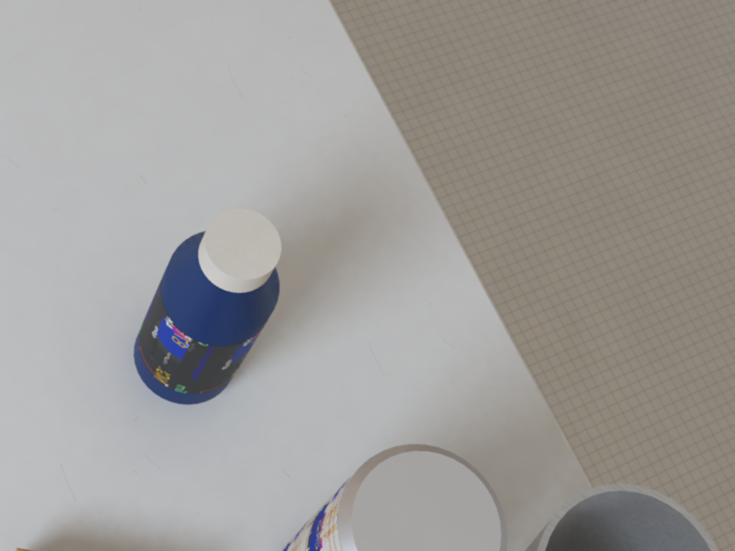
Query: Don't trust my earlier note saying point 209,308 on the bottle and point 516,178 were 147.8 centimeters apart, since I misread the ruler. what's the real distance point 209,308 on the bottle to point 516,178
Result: 117.1 centimeters.
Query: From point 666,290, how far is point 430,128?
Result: 31.6 centimeters.
